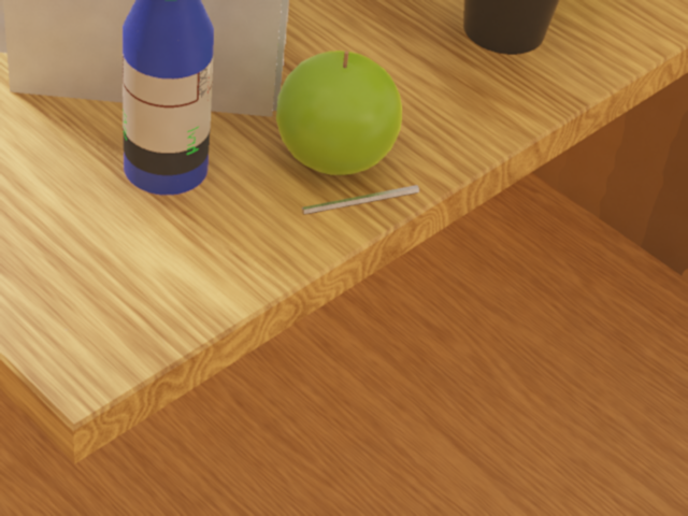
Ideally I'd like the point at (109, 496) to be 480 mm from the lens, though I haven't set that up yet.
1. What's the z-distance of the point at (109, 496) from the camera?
1716 mm, roughly.
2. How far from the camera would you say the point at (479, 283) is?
Around 2019 mm.
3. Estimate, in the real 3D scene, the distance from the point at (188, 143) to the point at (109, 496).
They're about 961 mm apart.
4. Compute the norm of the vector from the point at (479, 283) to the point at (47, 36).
About 1207 mm, straight-line.
